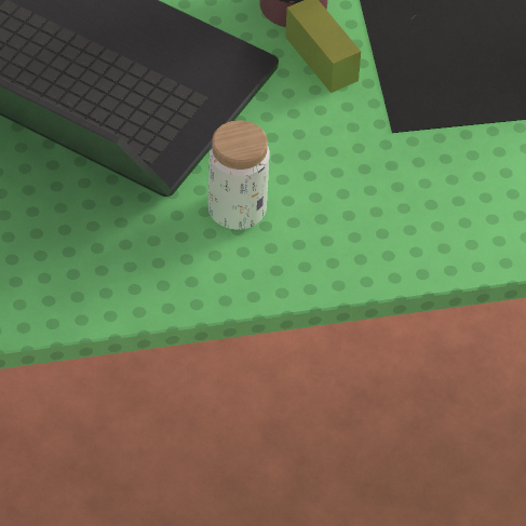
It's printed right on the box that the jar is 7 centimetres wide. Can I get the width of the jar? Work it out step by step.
True span ≈ 7.0 cm (from the question)
So the width is 7.0 cm.
